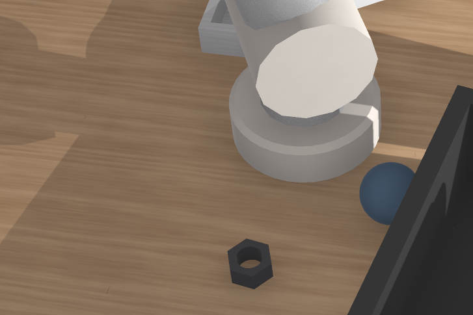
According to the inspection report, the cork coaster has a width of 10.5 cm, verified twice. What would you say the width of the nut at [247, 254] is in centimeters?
Probably around 2.5cm.
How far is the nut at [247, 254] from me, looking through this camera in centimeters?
It's 79.9cm away.
